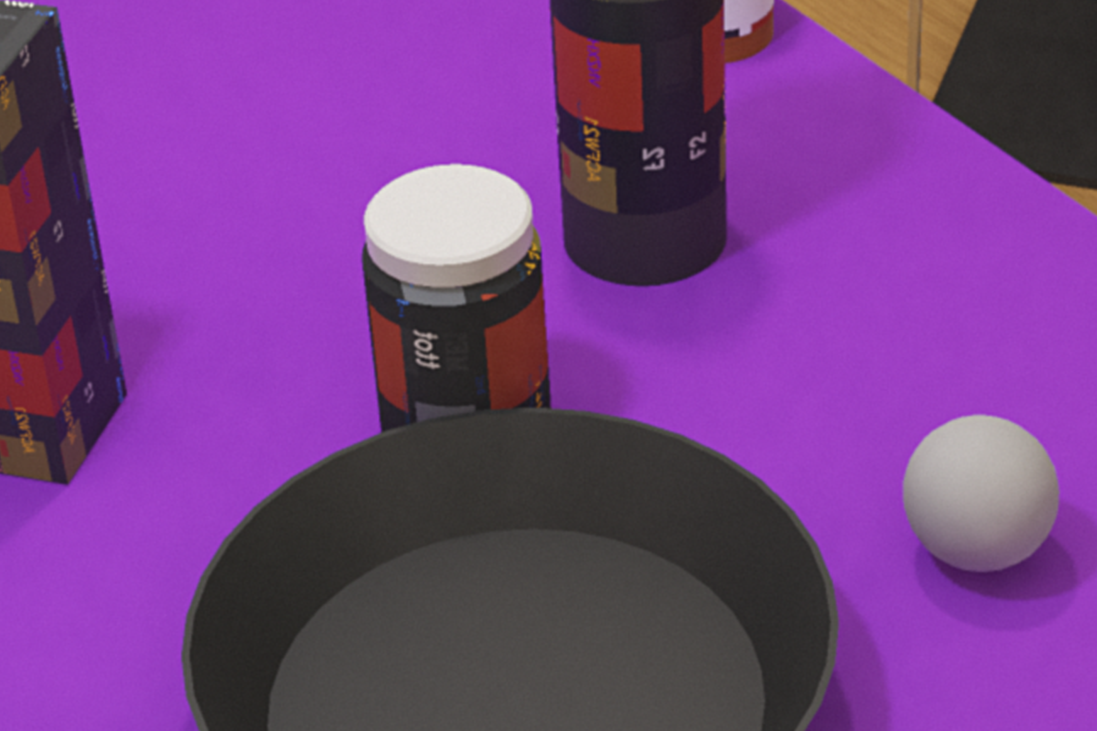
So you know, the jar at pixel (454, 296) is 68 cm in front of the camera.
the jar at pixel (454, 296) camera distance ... 68 cm
